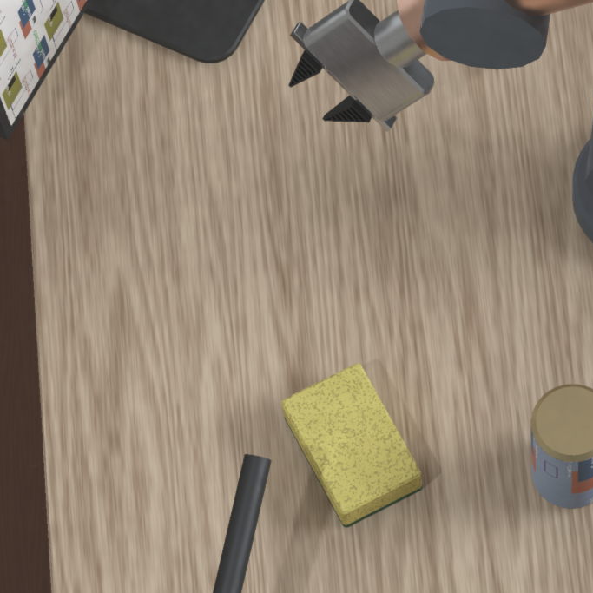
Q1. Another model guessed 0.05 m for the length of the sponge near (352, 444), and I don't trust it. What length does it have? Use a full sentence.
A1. The span of the sponge near (352, 444) along its longest direction is 0.12 m.

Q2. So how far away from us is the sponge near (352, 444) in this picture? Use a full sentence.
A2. The sponge near (352, 444) has a depth from the camera of 2.3 m.

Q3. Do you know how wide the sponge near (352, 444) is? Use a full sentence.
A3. Measured across, the sponge near (352, 444) comes to 0.08 m.

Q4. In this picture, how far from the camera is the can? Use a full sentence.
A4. The z-distance from the camera to the can is 2.21 m.

